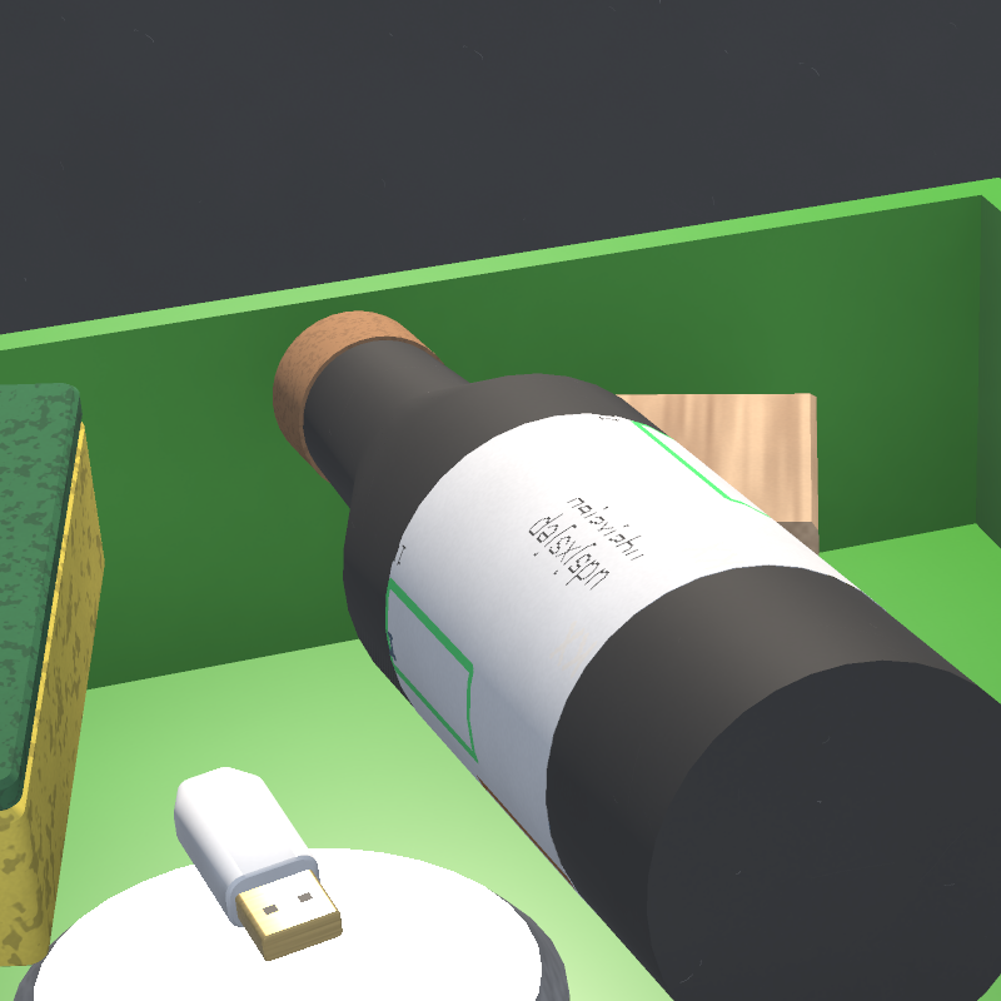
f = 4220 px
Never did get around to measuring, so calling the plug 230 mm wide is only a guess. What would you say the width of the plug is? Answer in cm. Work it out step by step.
Distance ≈ 65.5 cm
Endpoints: (211, 890), (298, 835)
Size in pixels = √((298 − 211)² + (890 − 835)²) = 103 px
Physical size = distance × size in pixels ÷ focal length = 65.5 × 103 ÷ 4220 = 1.6 cm
